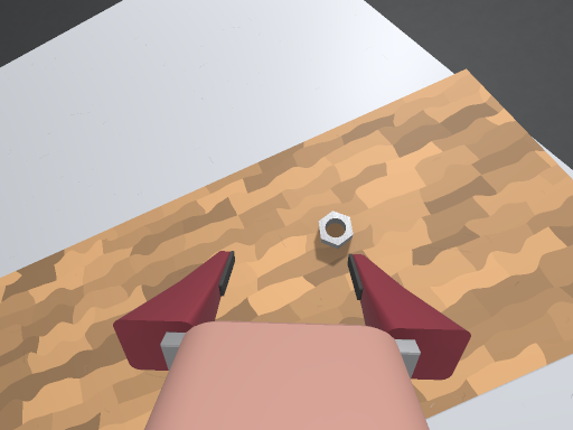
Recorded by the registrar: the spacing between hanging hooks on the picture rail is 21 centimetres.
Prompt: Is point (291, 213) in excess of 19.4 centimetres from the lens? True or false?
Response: true

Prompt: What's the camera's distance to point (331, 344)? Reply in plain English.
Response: Looks like 7.6 centimetres.

